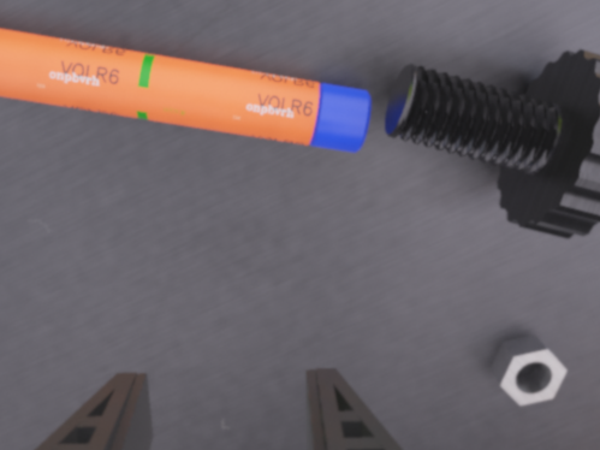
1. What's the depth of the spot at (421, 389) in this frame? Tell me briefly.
Maybe 22.6 centimeters.
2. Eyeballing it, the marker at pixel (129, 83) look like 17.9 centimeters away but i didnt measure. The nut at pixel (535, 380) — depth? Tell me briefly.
Approximately 22.2 centimeters.
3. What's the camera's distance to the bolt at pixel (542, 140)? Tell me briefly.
About 16.5 centimeters.
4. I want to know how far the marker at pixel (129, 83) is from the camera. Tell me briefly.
I'd say 16.8 centimeters.
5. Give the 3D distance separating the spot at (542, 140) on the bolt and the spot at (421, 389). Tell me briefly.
Approximately 10.1 centimeters.
